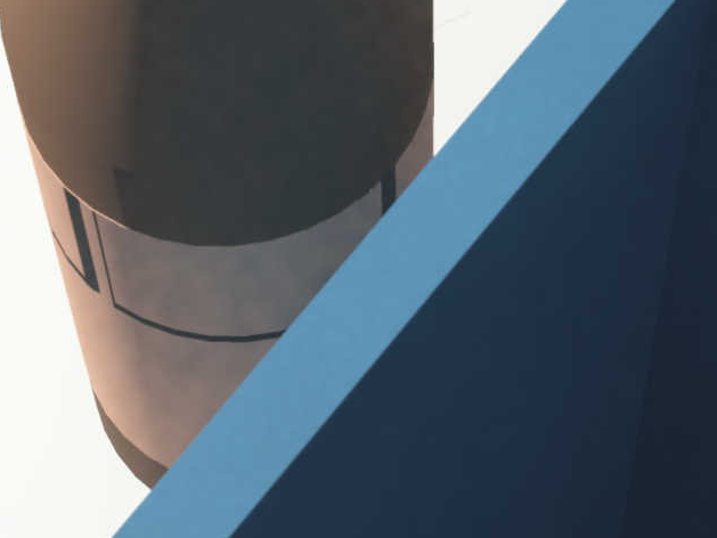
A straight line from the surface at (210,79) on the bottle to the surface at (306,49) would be 1 cm long.
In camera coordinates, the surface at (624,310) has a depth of 31.4 cm.
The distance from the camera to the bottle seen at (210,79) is 31.3 cm.
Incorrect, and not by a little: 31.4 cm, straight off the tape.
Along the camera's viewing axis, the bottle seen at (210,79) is 31.4 cm out.
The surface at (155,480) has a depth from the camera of 41.7 cm.
